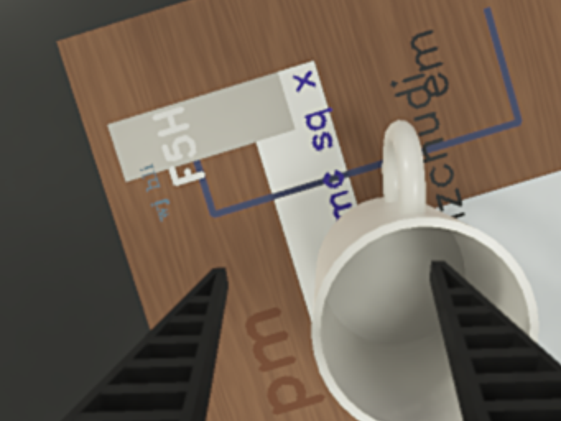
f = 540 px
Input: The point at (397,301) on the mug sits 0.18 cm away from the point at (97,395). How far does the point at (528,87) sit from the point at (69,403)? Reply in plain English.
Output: Approximately 0.298 metres.
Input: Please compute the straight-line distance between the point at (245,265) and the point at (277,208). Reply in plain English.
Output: Just about 0.035 metres.
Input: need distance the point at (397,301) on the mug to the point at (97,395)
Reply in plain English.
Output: About 0.181 metres, going by the photo. Is 0.18 cm a typo?
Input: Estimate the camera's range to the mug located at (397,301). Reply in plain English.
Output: It's roughly 0.283 metres from the lens.
